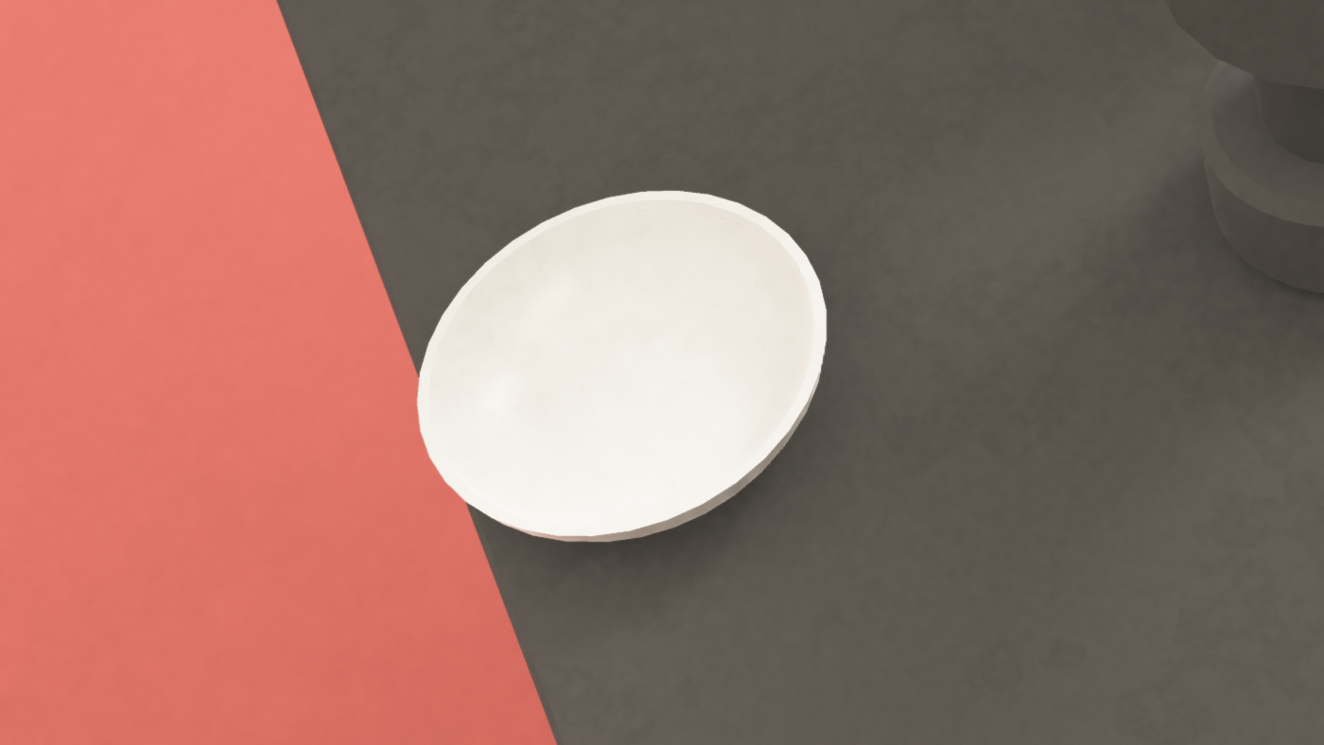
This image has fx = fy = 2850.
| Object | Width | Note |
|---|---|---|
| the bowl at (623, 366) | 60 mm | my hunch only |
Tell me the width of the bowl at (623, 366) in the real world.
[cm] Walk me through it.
Distance: about 72.7 cm
Edges: (429, 455), (818, 280)
Apparent span = sqrt((818 - 429)^2 + (455 - 280)^2) = 427 px
Actual span = distance * apparent span / focal length = 72.7 * 427 / 2850 = 10.9 cm
